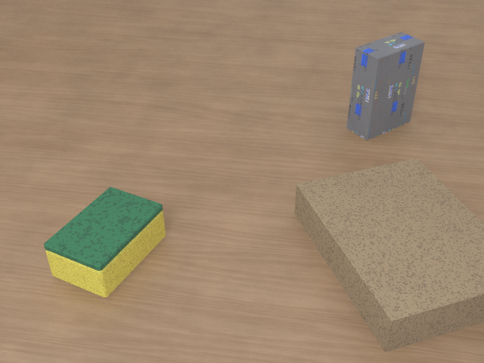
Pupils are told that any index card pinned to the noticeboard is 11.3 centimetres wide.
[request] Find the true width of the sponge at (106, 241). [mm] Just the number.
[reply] 63
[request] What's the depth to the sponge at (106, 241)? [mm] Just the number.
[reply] 483
